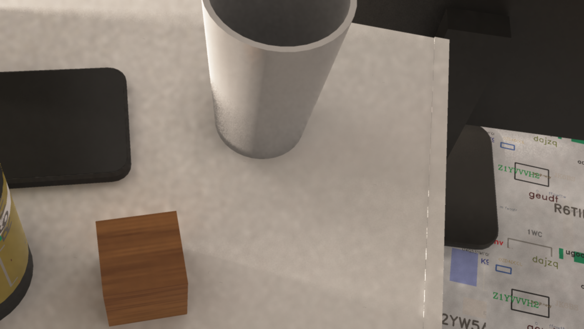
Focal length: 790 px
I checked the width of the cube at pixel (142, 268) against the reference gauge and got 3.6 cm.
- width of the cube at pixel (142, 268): 3.6 cm
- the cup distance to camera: 35.2 cm
